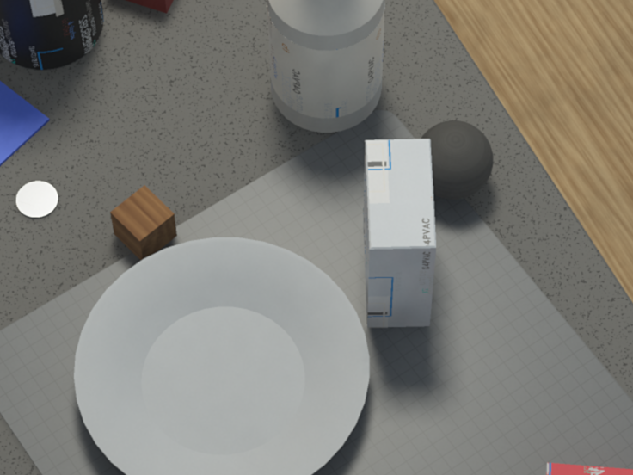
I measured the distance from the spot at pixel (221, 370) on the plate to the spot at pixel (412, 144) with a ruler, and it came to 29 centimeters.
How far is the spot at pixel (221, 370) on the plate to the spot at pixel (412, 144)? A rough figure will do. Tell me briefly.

From what you told me, 29 centimeters.

